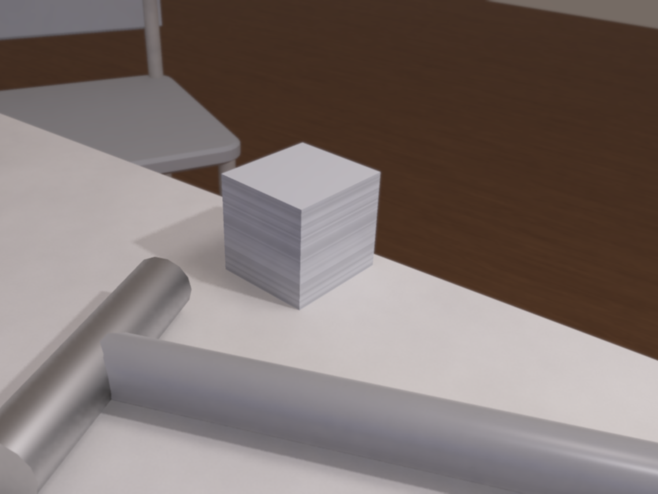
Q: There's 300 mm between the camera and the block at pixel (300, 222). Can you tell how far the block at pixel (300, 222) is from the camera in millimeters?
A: 300
